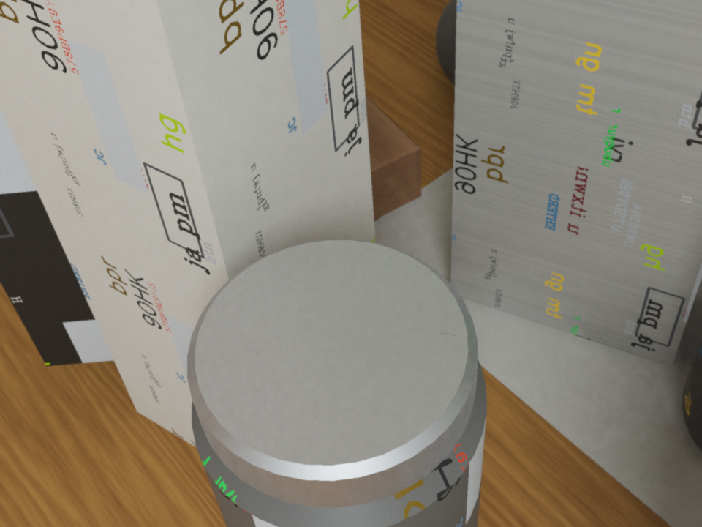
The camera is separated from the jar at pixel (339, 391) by 18.5 centimeters.
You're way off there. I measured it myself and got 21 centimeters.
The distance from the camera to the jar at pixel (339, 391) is 21 centimeters.
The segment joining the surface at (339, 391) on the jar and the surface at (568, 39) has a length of 16 centimeters.
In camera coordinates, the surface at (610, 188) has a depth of 34.9 centimeters.
